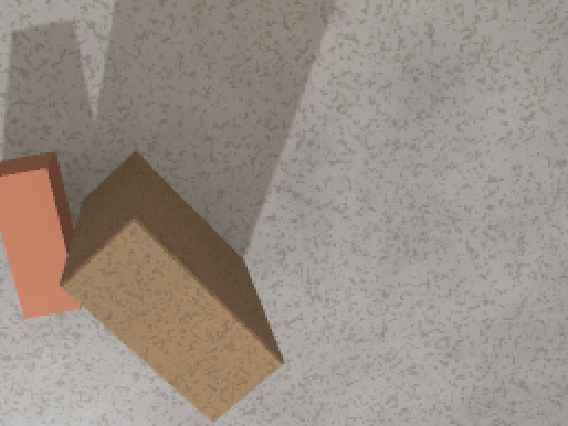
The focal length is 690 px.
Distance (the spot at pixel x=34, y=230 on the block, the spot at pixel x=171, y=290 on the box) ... 0.079 meters.
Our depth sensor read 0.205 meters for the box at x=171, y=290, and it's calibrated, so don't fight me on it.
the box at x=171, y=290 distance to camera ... 0.205 meters.
